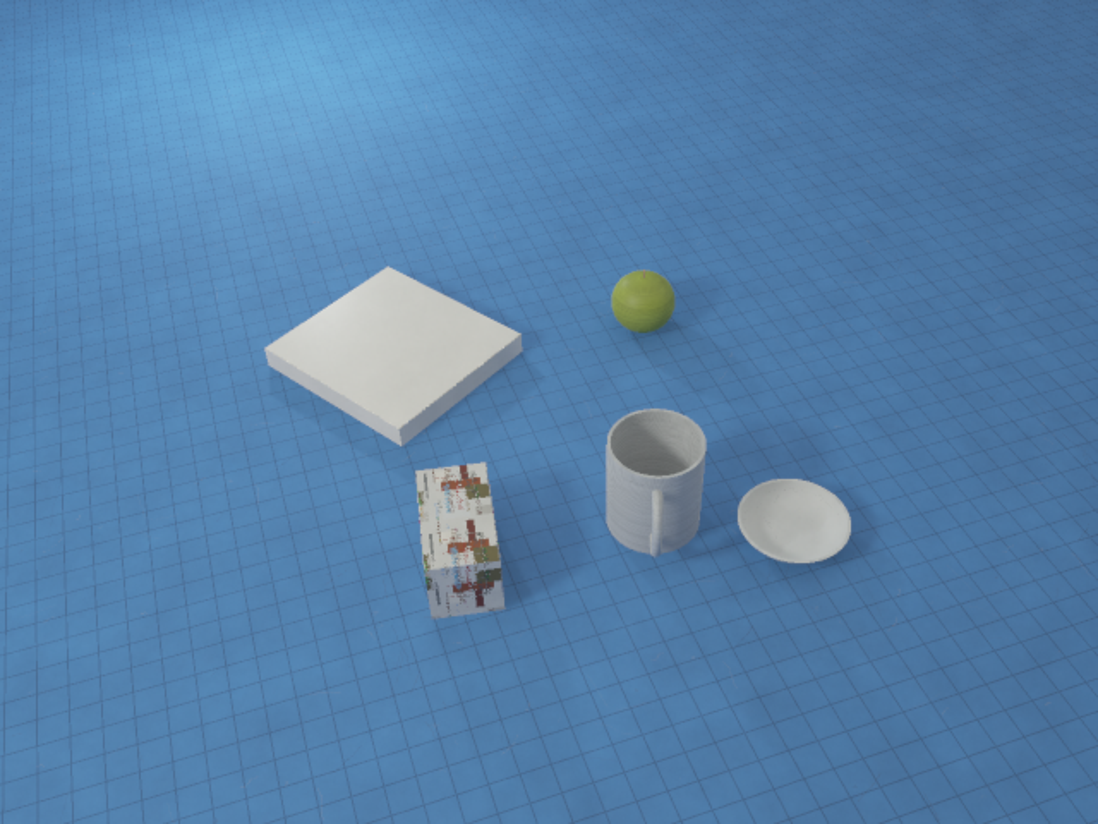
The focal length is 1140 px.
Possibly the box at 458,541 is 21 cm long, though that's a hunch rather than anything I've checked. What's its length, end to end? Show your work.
Distance ≈ 104.4 cm
Edges: (450, 466), (468, 613)
Apparent size = √((468 − 450)² + (613 − 466)²) = 148 px
Actual size = distance × apparent size ÷ focal length = 104.4 × 148 ÷ 1140 = 13.6 cm
